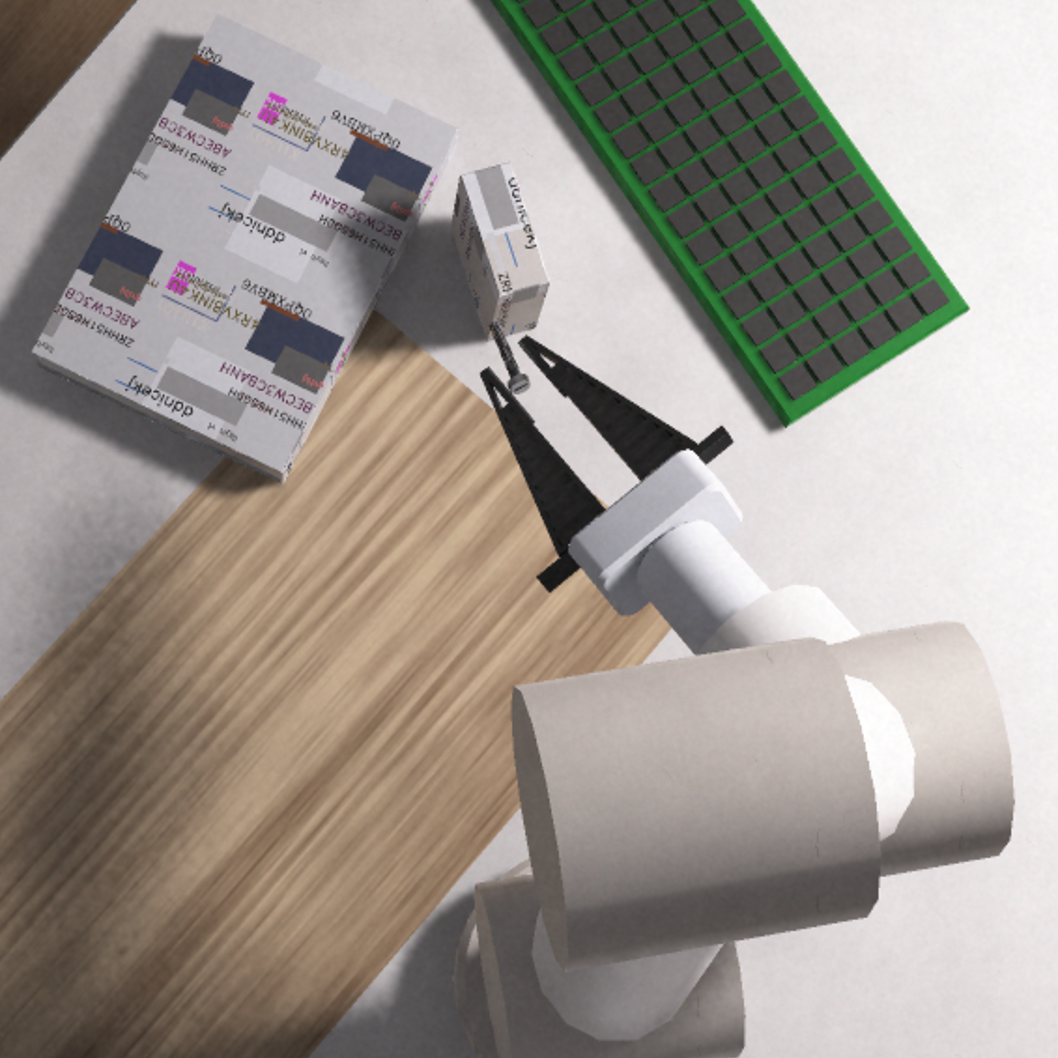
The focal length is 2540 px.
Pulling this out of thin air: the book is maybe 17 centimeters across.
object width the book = 16 centimeters.
